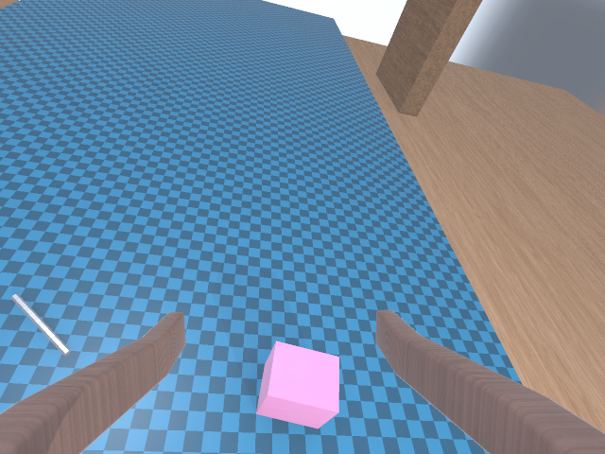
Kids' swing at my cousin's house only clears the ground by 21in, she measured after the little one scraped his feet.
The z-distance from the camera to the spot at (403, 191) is 22.2in.
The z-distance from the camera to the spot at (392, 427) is 11.4in.
